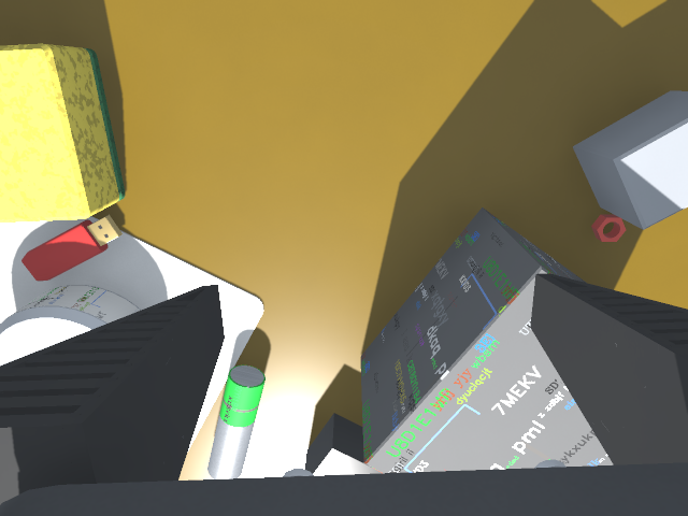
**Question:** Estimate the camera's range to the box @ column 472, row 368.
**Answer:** 7.4 inches

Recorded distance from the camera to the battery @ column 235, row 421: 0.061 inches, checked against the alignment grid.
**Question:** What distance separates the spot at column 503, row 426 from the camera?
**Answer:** 7.8 inches

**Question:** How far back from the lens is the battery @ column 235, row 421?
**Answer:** 0.061 inches can't be right. It looks like about 10.9 inches.

